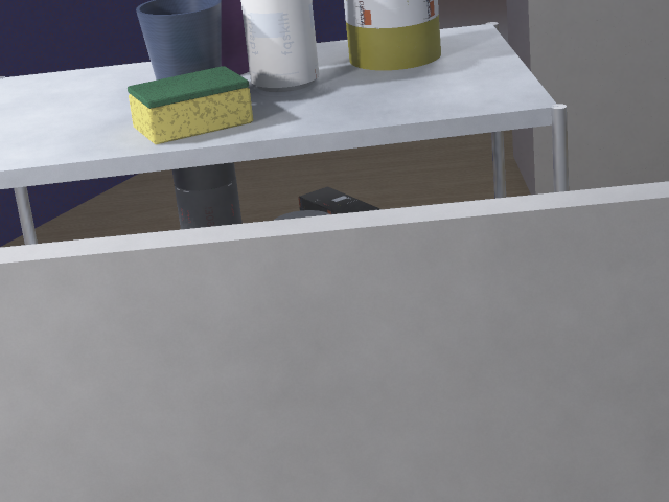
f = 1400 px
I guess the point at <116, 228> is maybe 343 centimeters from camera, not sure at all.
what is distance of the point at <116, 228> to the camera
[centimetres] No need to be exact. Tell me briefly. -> Somewhere near 448 centimeters.
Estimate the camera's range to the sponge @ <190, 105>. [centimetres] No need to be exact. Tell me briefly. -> Around 116 centimeters.
